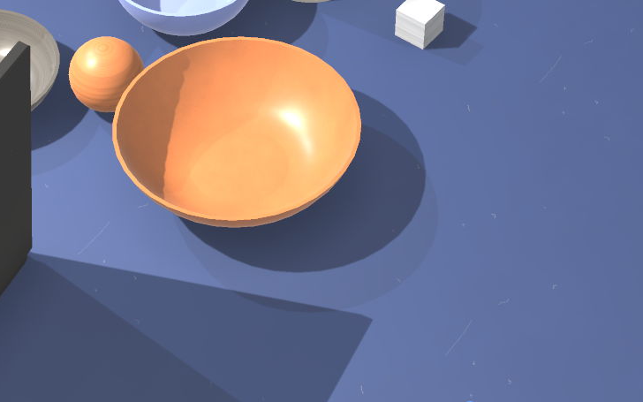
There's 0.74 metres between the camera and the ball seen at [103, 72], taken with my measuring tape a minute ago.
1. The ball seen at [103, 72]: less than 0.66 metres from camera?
no
